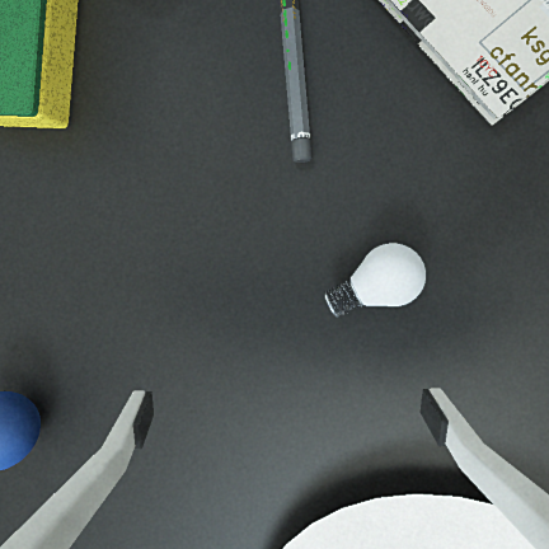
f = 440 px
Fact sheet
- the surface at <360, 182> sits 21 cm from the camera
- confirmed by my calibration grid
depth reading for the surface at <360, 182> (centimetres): 21
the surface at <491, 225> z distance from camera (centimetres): 20
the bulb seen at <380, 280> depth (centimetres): 18
